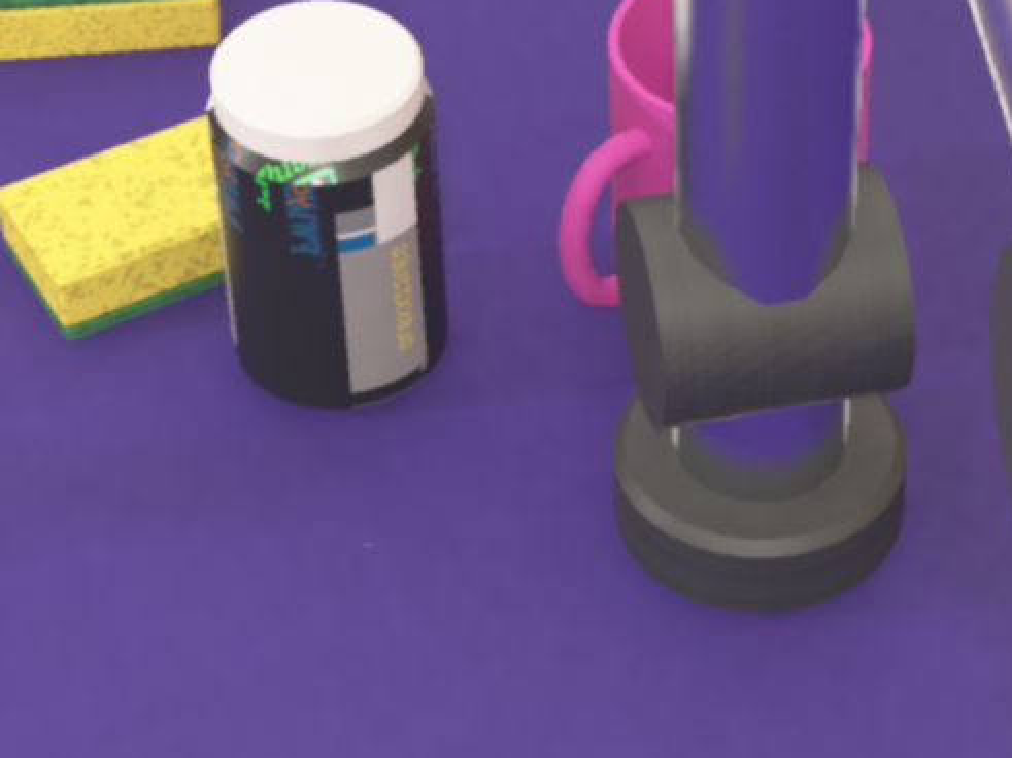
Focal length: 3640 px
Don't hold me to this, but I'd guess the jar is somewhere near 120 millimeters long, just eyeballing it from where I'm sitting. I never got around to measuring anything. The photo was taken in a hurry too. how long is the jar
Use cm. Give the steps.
Distance from the camera ≈ 122.6 cm
Edge pixels: (313, 2), (340, 409)
Span in pixels = √((340 - 313)² + (409 - 2)²) = 408 px
Physical span = distance from the camera · span in pixels / focal length = 122.6 · 408 / 3640 = 13.7 cm
